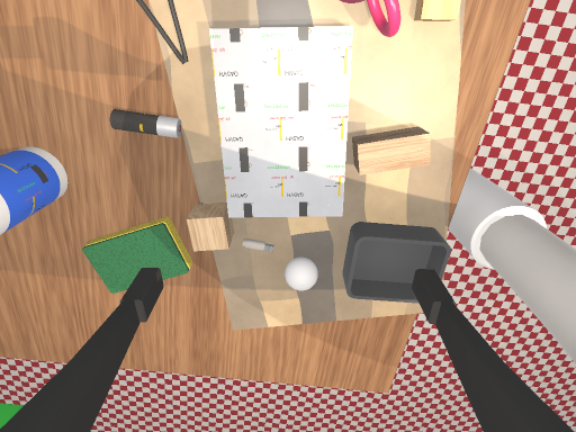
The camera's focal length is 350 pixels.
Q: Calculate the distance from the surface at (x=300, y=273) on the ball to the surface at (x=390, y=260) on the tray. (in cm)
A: 12.5 cm
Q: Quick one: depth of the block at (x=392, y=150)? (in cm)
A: 36.1 cm
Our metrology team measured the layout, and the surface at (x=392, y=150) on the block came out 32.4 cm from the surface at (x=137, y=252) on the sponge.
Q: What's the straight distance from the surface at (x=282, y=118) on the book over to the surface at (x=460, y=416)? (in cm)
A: 224.6 cm
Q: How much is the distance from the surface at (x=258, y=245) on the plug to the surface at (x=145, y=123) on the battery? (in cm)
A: 19.2 cm
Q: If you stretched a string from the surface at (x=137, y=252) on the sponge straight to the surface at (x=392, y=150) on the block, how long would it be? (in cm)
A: 32.4 cm
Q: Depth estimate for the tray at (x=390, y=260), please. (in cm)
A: 45.7 cm
